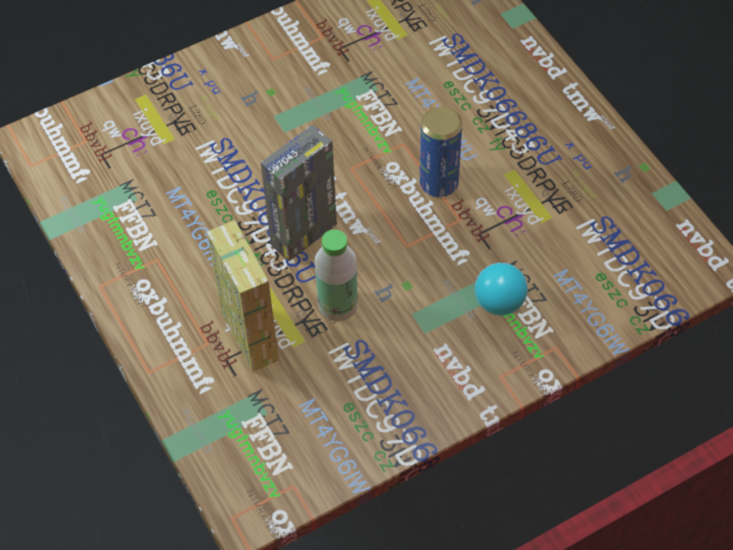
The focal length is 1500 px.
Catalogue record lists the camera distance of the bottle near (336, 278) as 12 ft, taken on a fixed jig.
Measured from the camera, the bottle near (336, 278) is 12 ft away.
